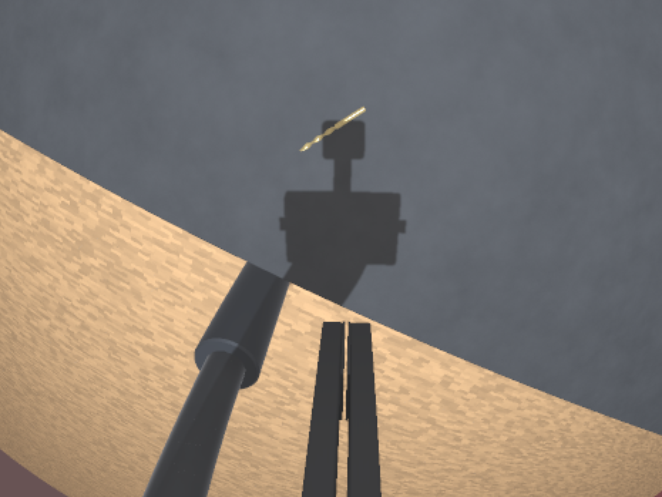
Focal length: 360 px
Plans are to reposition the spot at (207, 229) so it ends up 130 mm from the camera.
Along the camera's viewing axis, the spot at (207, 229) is 374 mm out.
